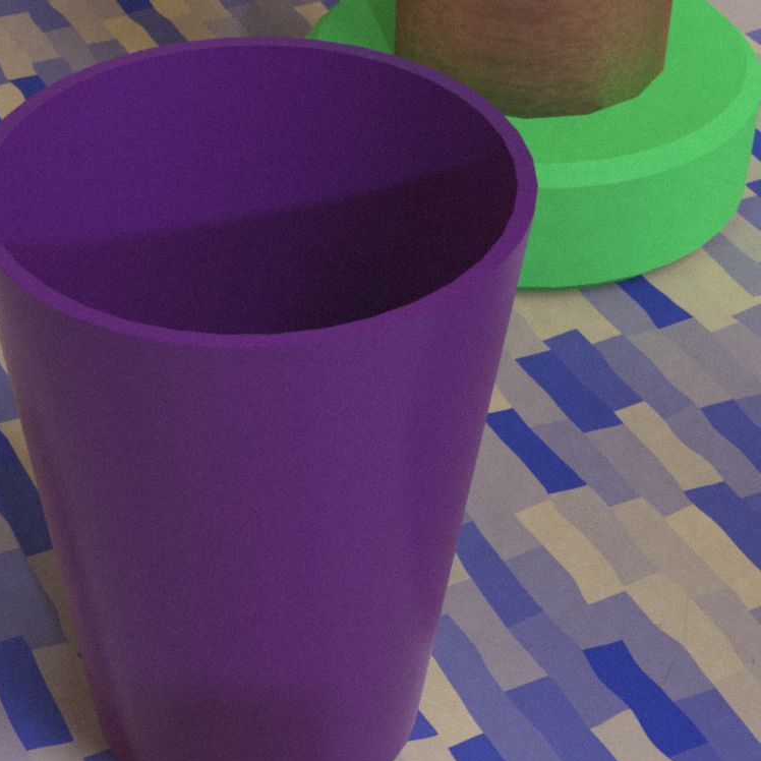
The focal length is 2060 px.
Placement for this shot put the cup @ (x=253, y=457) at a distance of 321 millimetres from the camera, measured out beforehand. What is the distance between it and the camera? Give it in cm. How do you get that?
Distance = 32.1 cm (from the question)
No estimate is needed, so the answer is 32.1 cm.
